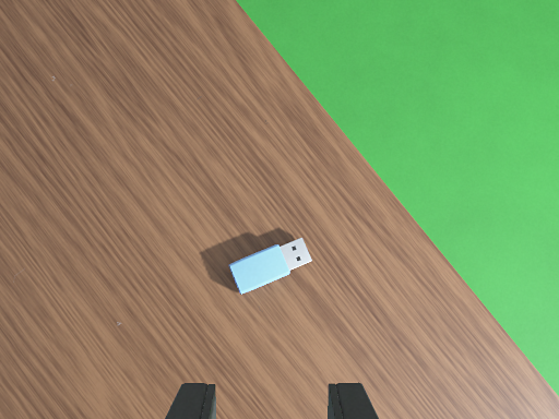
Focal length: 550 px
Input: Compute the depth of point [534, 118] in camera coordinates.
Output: 29.3 centimetres
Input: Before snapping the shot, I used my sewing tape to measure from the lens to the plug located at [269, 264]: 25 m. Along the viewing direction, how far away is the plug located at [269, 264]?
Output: Roughly 25.1 centimetres. The 25 m figure must have the wrong number or unit.
